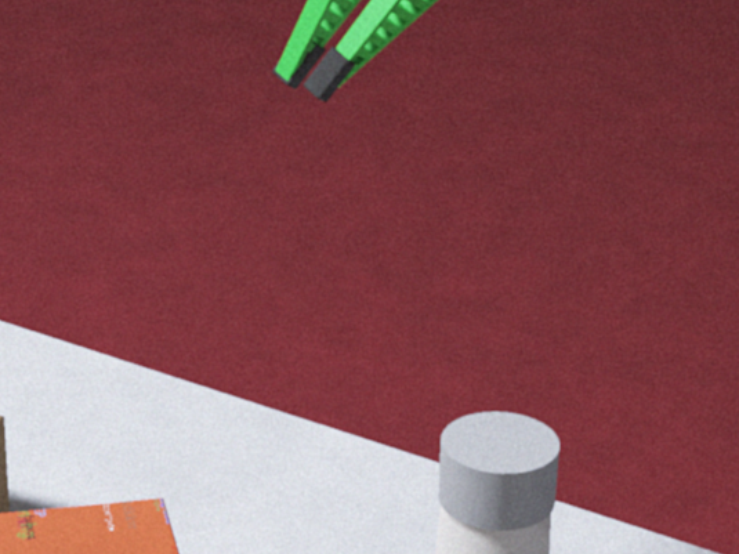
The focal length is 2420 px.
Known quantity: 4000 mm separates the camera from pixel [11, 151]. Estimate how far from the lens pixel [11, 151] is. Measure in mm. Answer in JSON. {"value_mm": 4000}
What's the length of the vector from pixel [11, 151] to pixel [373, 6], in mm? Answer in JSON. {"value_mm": 2865}
